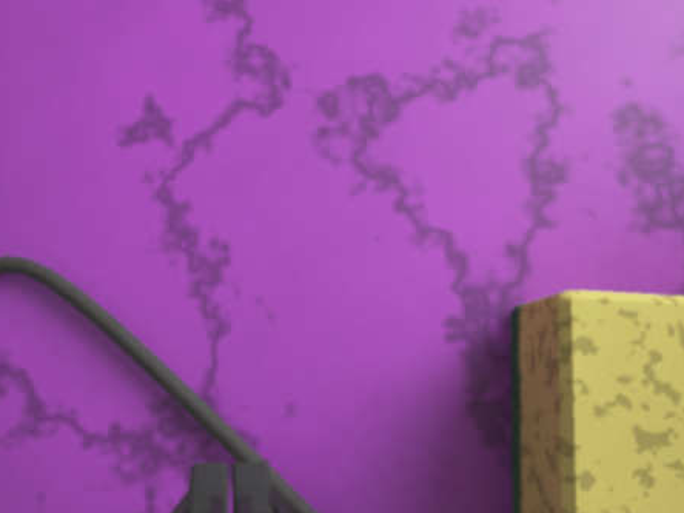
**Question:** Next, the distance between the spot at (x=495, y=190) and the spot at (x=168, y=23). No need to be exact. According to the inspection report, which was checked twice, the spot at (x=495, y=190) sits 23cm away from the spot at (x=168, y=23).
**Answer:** 23cm

